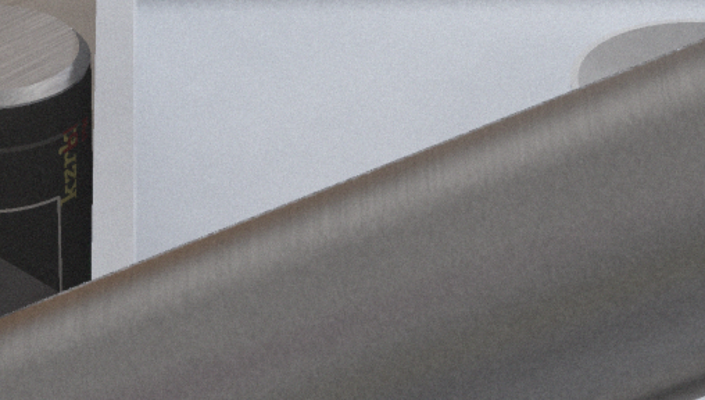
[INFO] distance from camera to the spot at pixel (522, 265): 89.9 cm.
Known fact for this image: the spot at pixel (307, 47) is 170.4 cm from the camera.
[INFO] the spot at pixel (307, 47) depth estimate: 170.4 cm.
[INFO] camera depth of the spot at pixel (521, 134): 92 cm.
